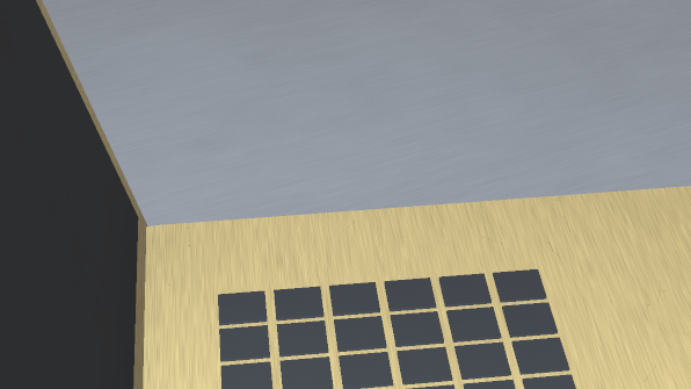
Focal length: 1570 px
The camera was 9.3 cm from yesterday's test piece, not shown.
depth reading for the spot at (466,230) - 56.8 cm
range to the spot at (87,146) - 52.4 cm
